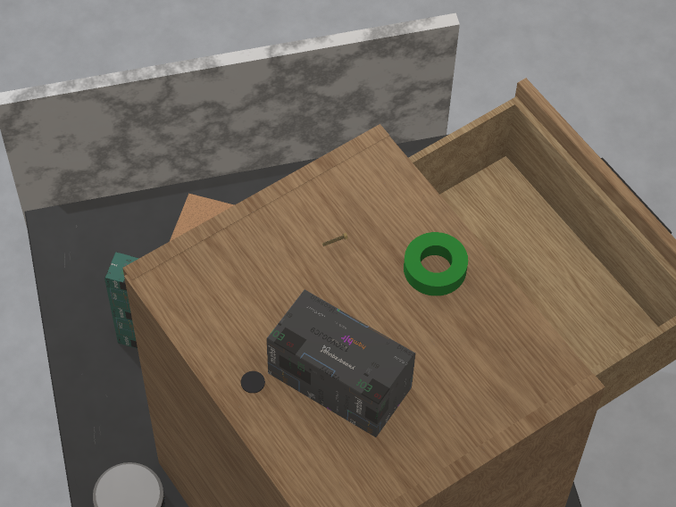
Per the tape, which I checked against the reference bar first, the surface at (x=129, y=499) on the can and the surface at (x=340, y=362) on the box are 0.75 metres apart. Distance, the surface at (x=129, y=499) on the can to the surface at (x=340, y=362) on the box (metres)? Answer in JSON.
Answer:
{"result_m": 0.75}
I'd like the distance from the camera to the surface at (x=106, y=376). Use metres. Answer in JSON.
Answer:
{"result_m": 2.9}
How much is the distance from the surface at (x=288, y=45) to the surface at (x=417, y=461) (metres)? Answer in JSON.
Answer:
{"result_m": 1.13}
